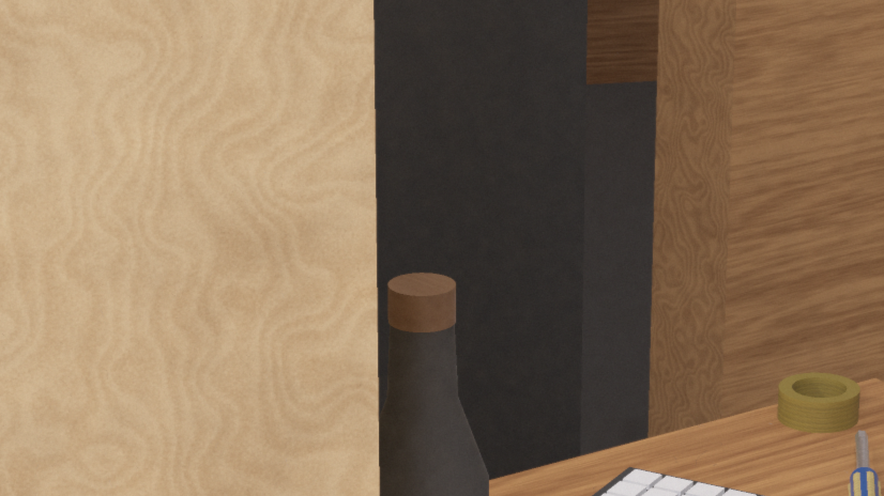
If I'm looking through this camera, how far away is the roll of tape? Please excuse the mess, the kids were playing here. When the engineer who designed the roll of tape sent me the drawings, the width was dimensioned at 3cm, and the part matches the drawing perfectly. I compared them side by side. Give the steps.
Actual size = 3.0 cm (given)
Endpoints: (778, 403), (858, 403)
Size in the image = 858 - 778 = 80 px
Focal length ≈ 3210 px
Depth = focal length * actual size / size in the image = 3210 * 3.0 / 80 = 120.4 cm
